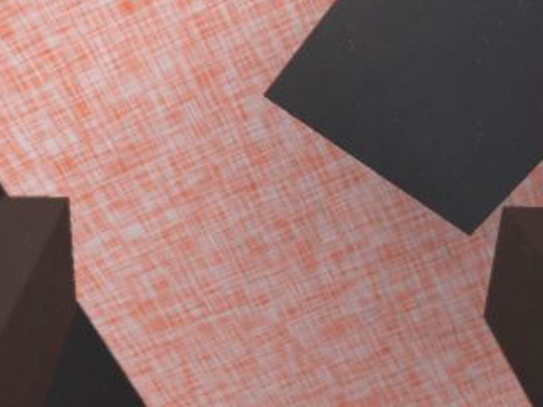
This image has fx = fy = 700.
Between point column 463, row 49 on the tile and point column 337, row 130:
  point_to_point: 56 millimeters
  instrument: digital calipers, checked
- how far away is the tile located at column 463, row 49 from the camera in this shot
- That's 265 millimeters.
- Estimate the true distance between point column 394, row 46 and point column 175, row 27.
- 82 millimeters
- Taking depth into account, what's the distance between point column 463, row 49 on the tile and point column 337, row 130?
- According to the information above, 56 millimeters.
